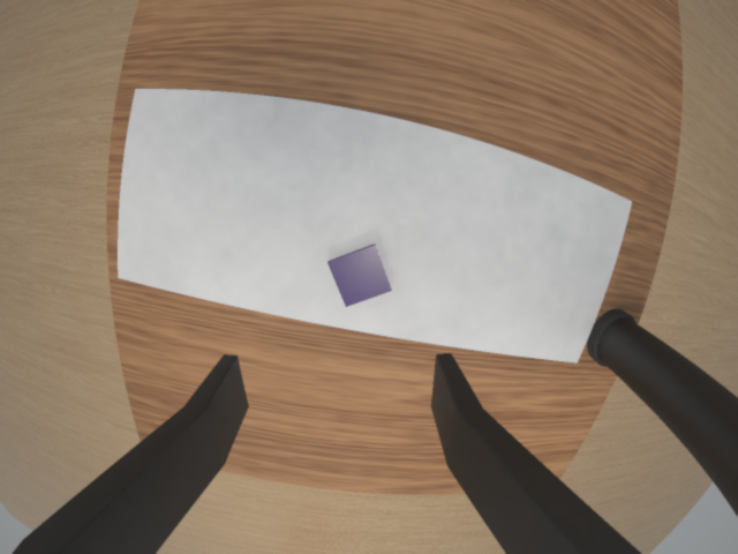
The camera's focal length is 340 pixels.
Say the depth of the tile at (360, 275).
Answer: Approximately 38.8 cm
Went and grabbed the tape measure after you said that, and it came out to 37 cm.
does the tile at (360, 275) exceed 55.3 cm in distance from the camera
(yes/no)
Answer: No
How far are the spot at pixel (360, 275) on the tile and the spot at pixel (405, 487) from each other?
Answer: Approximately 36.9 cm
